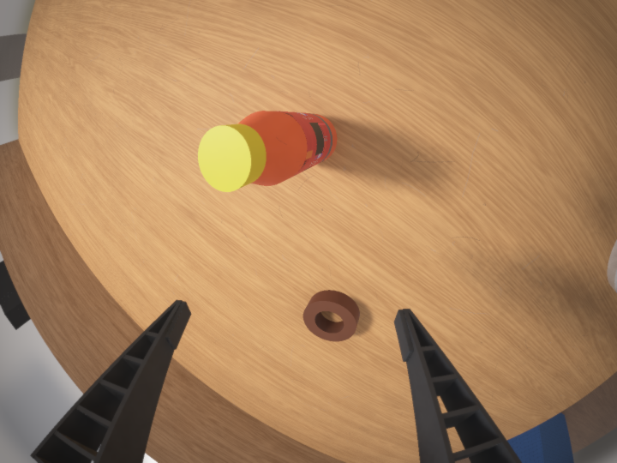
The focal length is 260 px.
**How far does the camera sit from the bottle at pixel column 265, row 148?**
11.1 cm

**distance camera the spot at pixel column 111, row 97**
27.1 cm

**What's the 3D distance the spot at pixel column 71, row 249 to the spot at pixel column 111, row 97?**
54.3 cm

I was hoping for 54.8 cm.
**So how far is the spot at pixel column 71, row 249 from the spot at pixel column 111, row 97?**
54.3 cm

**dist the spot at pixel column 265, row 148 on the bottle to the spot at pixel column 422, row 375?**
10.7 cm

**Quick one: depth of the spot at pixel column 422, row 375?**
6.4 cm

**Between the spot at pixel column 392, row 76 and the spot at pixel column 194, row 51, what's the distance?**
20.2 cm

